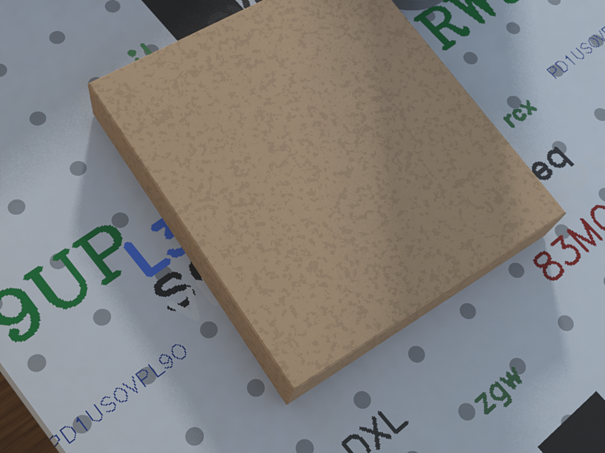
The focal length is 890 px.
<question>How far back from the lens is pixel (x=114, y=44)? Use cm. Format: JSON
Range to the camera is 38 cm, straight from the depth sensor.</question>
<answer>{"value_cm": 38}</answer>
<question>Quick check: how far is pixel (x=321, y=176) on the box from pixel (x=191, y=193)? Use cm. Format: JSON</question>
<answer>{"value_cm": 5}</answer>
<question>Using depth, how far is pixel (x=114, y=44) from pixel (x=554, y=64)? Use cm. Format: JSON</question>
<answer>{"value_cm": 19.7}</answer>
